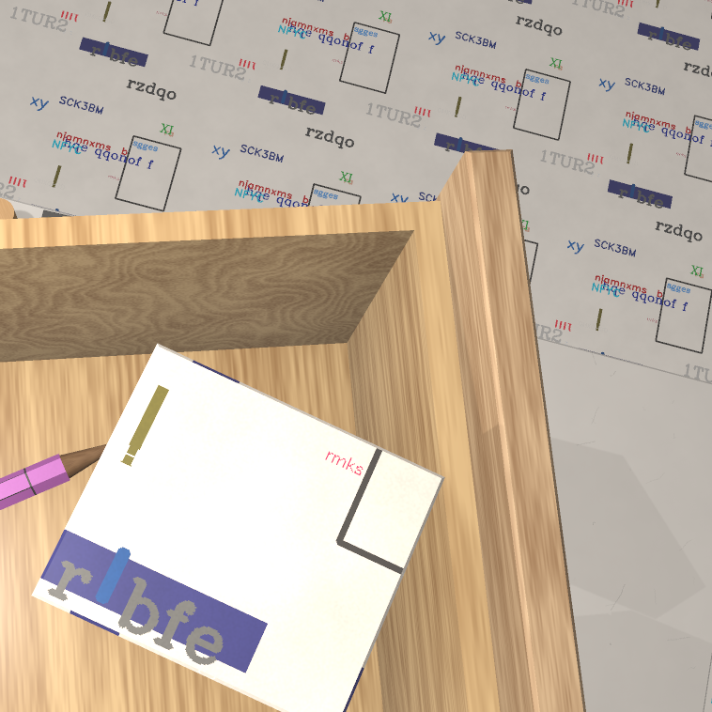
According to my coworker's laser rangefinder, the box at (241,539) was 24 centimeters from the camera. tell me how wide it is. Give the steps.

Distance = 24.0 cm (given)
Endpoints: (95, 469), (389, 606)
Size in the image = sqrt((389 - 95)^2 + (606 - 469)^2) = 324 px
Focal length ≈ 1040 px
True size = distance * size in the image / focal length = 24.0 * 324 / 1040 = 7.5 cm
